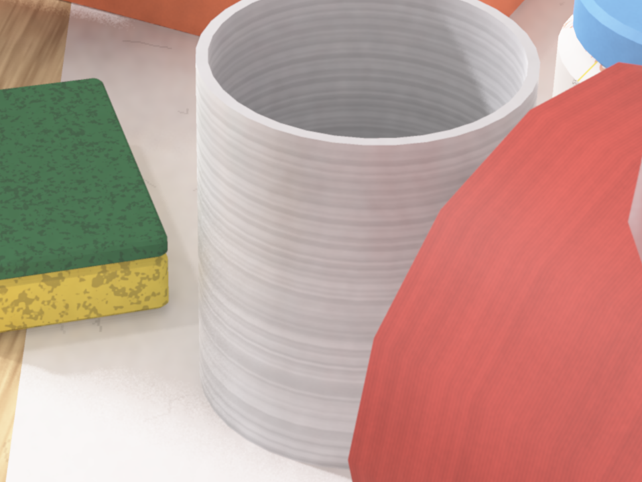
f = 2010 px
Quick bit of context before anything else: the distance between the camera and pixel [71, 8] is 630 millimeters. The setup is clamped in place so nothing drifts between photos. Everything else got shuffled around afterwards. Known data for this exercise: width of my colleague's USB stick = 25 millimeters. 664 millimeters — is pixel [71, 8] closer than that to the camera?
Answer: Yes.
